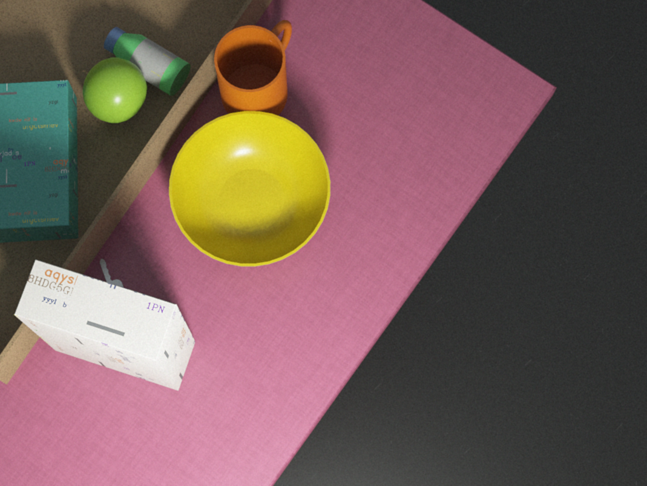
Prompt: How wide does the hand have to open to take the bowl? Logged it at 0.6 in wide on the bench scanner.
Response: Roughly 0.6 ft. The 0.6 in figure must have the wrong number or unit.

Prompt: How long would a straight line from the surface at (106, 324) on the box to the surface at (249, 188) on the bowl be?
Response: About 1.1 ft apart.

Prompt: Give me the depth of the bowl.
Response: The bowl sits about 5.2 ft away.

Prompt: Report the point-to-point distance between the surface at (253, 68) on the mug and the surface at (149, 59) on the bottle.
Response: Straight line: 0.4 ft.

